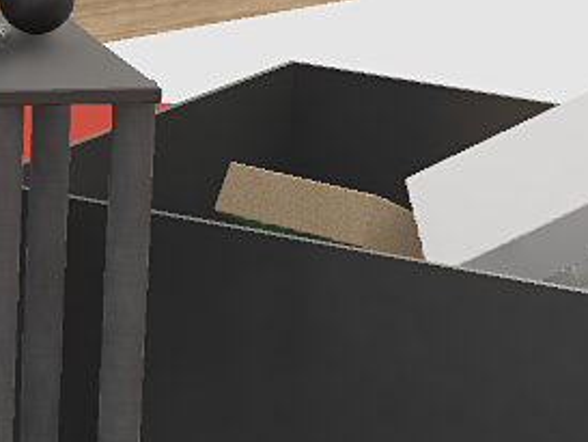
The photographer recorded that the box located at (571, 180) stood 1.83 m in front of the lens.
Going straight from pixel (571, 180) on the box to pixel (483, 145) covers 0.09 m.
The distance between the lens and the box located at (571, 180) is 1.83 m.
